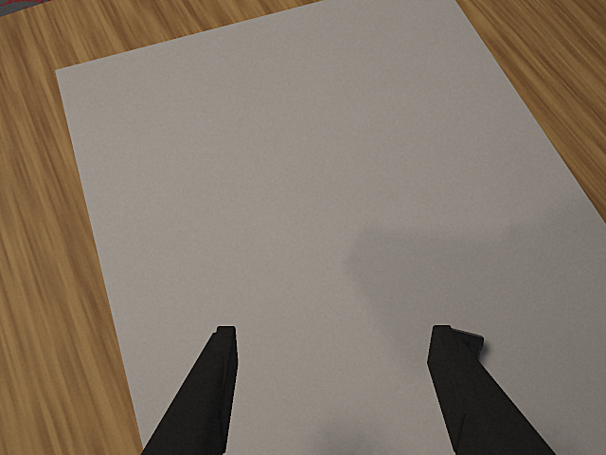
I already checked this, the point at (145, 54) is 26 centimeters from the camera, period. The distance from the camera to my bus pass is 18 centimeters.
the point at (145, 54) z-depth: 26 centimeters
